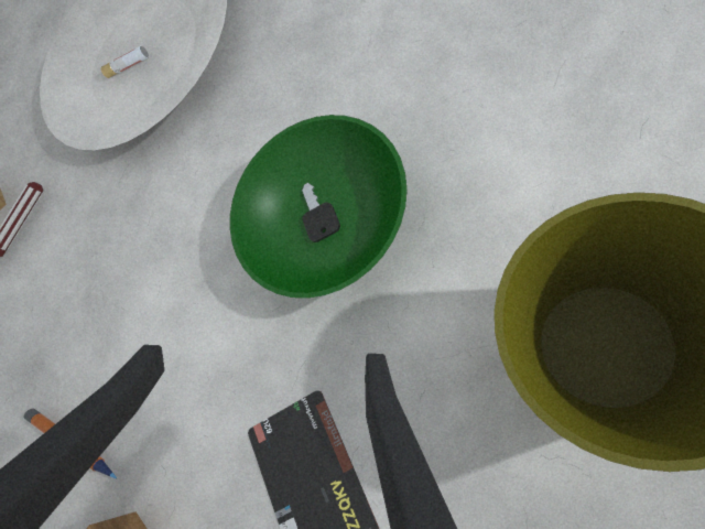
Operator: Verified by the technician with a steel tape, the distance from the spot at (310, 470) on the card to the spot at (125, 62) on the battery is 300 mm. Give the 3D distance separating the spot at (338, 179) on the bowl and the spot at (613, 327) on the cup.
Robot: A straight line from the spot at (338, 179) on the bowl to the spot at (613, 327) on the cup would be 145 mm long.
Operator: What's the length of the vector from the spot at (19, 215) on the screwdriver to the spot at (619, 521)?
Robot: The spot at (19, 215) on the screwdriver and the spot at (619, 521) are 394 mm apart.
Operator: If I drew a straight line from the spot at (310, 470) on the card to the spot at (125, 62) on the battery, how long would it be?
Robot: As the crow flies, the spot at (310, 470) on the card to the spot at (125, 62) on the battery is 300 mm.
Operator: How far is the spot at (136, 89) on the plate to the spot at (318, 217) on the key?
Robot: Straight-line distance, the spot at (136, 89) on the plate to the spot at (318, 217) on the key: 188 mm.
